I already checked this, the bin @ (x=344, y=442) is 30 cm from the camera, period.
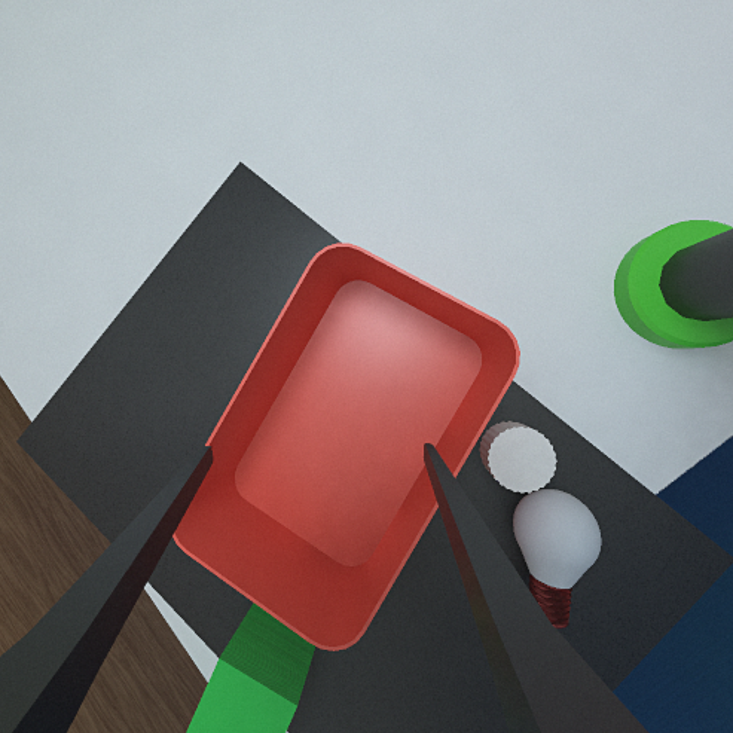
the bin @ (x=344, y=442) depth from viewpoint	30 cm
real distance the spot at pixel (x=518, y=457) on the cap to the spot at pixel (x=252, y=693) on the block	23.7 cm
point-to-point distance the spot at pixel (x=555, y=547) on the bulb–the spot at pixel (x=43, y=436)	42.8 cm
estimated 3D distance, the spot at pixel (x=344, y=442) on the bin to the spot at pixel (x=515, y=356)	15.3 cm
